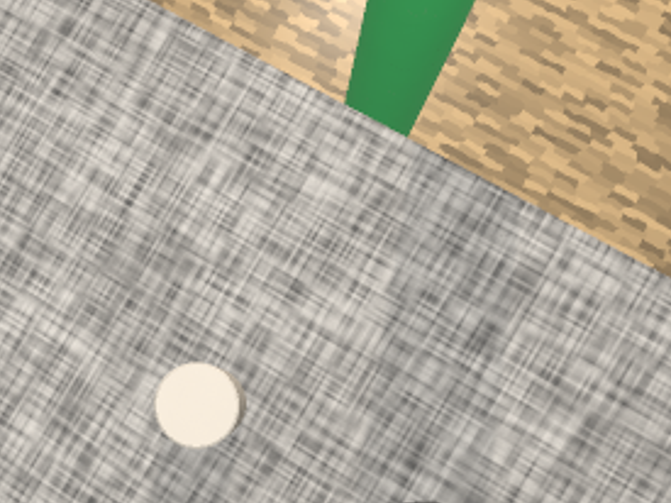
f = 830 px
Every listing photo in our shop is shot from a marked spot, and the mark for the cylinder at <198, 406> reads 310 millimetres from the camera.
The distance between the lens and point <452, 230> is 396 millimetres.
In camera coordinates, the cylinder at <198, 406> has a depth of 310 millimetres.
